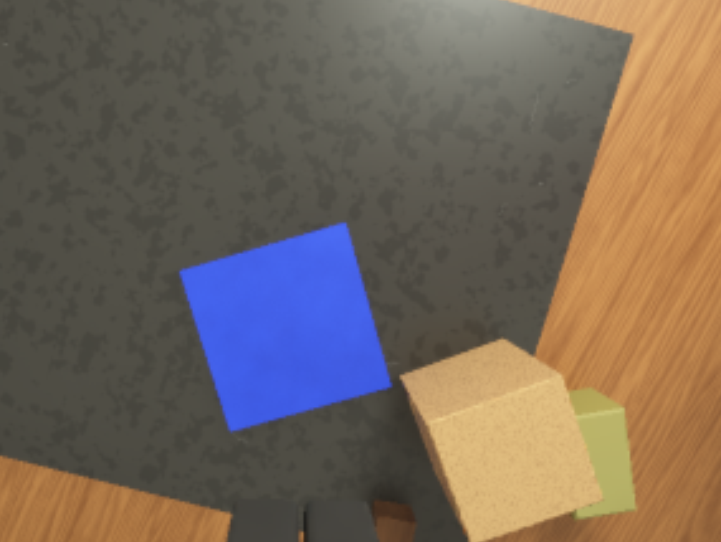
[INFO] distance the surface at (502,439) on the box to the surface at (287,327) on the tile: 14cm
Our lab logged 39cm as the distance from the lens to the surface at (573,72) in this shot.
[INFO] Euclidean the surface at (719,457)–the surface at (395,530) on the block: 19cm
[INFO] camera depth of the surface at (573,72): 39cm
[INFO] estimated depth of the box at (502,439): 30cm
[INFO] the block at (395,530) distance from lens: 38cm
